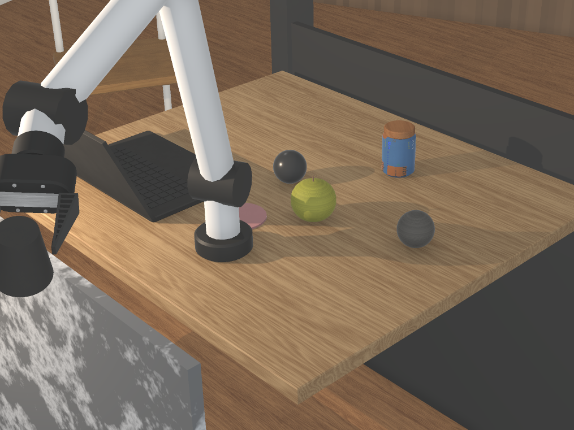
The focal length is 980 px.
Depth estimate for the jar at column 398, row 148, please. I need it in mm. Around 1913 mm.
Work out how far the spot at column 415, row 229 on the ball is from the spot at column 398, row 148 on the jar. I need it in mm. Straight line: 281 mm.
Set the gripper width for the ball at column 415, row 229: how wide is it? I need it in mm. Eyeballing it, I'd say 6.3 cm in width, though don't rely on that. Approximately 65 mm.
